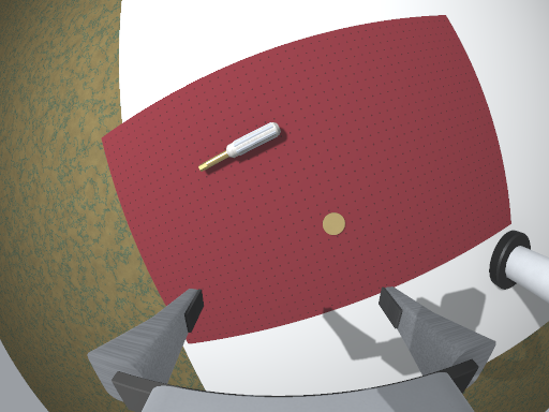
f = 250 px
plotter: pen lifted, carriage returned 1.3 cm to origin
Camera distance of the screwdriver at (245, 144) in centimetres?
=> 24.2
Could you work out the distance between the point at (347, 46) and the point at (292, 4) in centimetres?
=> 8.8
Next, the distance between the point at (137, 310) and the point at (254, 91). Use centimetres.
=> 127.8
